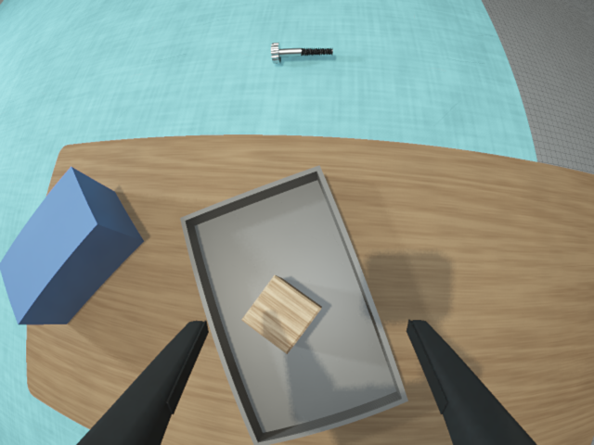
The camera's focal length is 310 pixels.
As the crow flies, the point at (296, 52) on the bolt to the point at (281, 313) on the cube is 20.3 centimeters.
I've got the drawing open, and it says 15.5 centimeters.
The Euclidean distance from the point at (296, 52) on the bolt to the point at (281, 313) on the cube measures 15.5 centimeters.
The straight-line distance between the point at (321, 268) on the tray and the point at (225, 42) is 17.6 centimeters.
